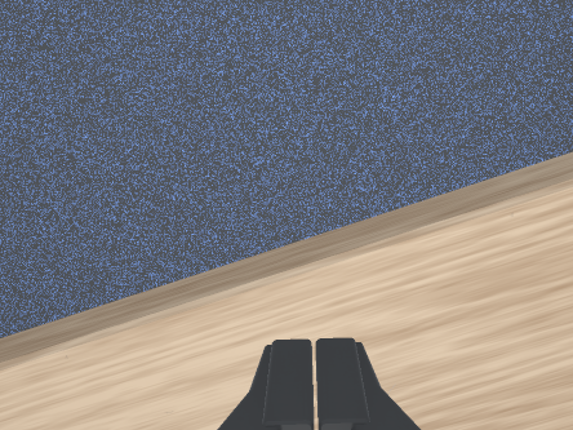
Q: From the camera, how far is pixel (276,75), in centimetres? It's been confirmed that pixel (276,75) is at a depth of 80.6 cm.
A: 80.6
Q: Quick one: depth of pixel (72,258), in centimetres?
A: 90.5
